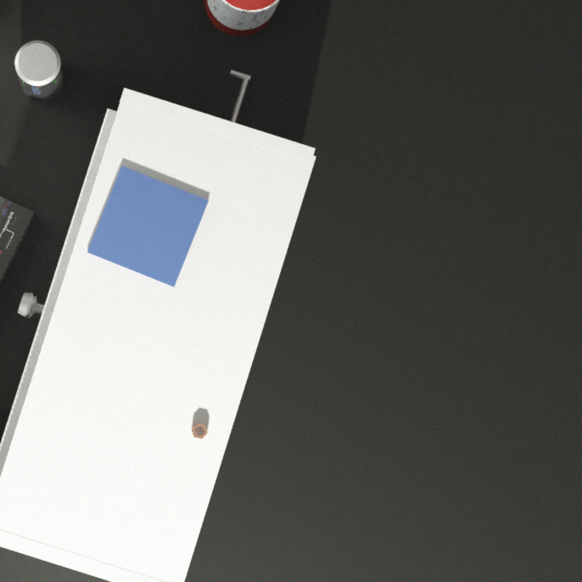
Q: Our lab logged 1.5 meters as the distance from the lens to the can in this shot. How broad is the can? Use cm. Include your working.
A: Distance from the camera = 150.0 cm (as stated)
Edge pixels: (18, 78), (60, 64)
Apparent size = sqrt((60 - 18)^2 + (78 - 64)^2) = 44 px
Focal length ≈ 1670 px
Real size = distance from the camera * apparent size / focal length = 150.0 * 44 / 1670 = 4.0 cm
